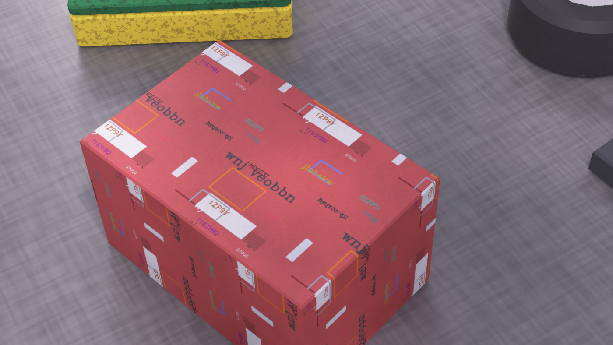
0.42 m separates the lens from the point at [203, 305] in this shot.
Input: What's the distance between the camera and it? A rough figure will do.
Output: 0.42 m
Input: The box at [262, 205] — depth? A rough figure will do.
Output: 0.38 m
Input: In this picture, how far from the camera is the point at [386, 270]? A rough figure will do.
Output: 0.4 m
